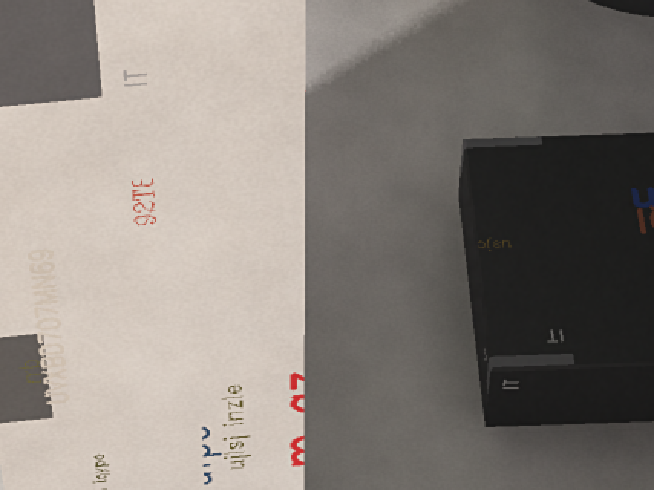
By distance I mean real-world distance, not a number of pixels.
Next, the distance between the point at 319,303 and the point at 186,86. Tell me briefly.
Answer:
Roughly 12.2 inches in a straight line.
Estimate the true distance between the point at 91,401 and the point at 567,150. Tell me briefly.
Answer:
About 11.1 inches.
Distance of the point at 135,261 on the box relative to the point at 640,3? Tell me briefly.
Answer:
Roughly 15.1 inches.
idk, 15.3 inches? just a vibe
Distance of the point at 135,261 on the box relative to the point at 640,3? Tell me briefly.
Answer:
Around 15.1 inches.
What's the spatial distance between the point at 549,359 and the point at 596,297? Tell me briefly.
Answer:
1 inch
